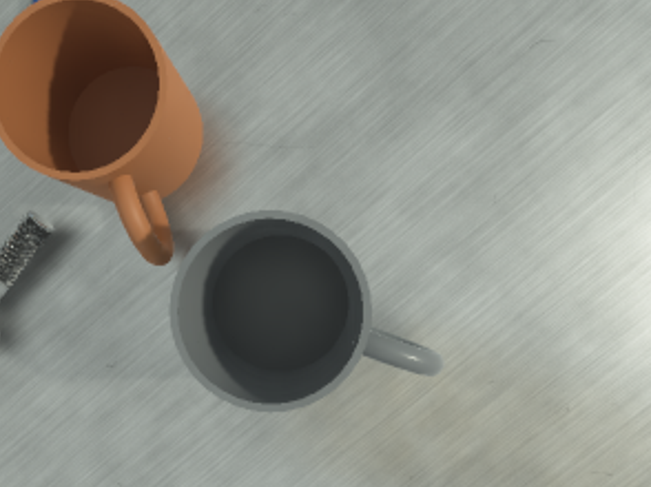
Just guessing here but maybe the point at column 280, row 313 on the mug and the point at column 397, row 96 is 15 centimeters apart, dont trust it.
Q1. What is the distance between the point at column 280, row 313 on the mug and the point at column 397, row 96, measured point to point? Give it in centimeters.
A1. 12.1

